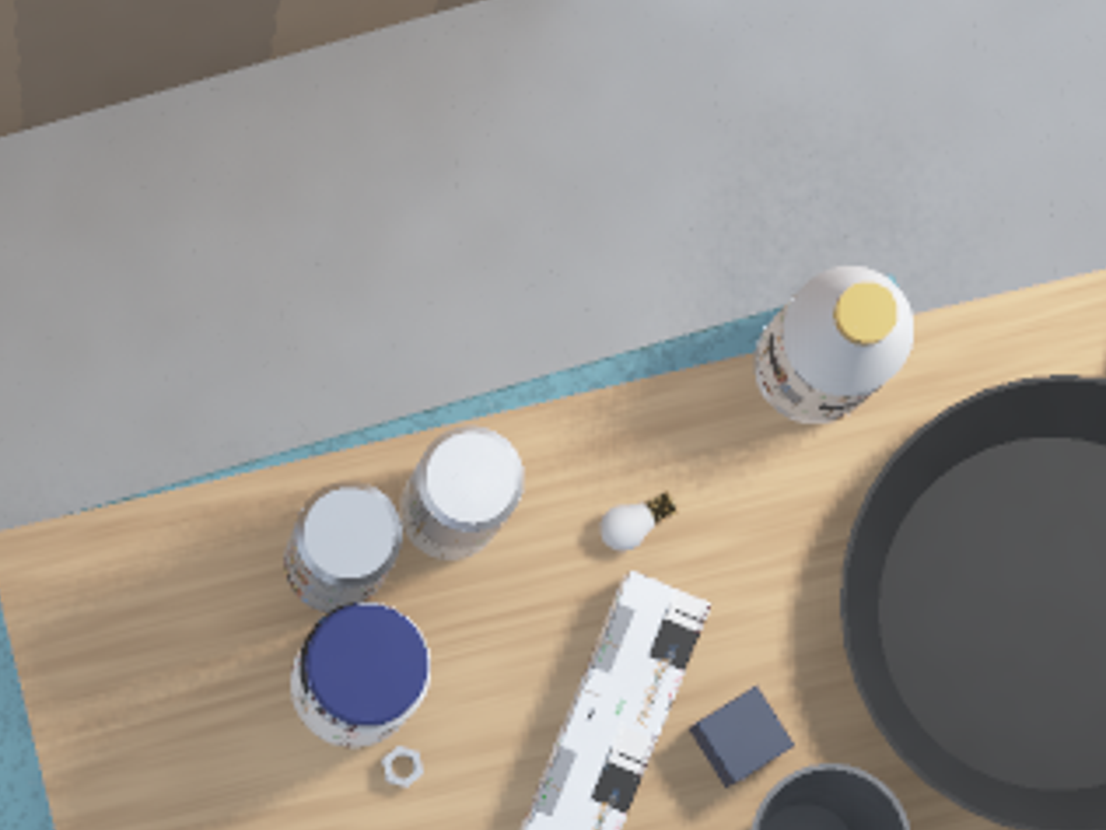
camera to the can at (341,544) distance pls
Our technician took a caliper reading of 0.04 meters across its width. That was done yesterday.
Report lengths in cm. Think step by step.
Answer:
Actual span = 4.0 cm (your figure)
Edge pixels: (295, 524), (386, 569)
Span in pixels = sqrt((386 - 295)^2 + (569 - 524)^2) = 102 px
Focal length ≈ 4740 px
Depth = focal length * actual span / span in pixels = 4740 * 4.0 / 102 = 185.9 cm
